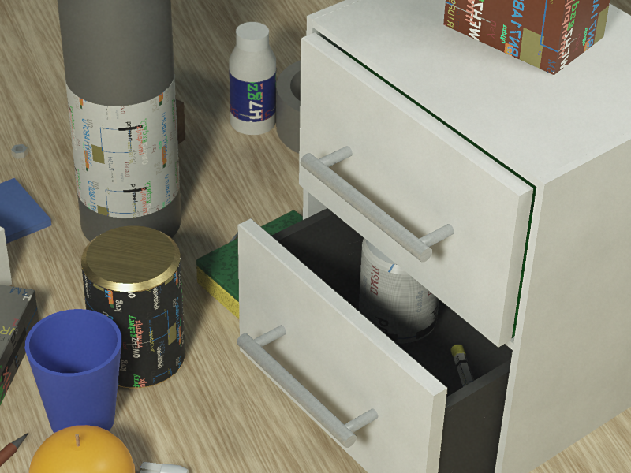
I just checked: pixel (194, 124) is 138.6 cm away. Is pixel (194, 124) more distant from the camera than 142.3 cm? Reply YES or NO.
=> NO
